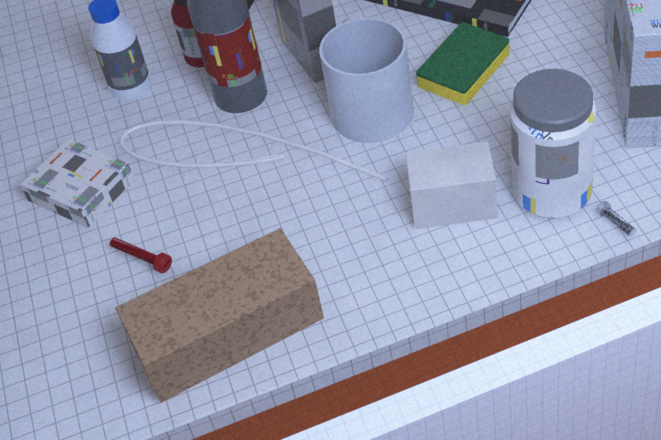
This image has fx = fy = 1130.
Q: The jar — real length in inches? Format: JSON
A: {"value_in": 5.8}
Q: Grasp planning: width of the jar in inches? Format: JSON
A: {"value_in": 3}
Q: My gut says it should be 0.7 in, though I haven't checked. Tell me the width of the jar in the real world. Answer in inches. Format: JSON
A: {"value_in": 3}
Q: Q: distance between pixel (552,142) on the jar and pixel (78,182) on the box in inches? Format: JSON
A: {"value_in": 19.3}
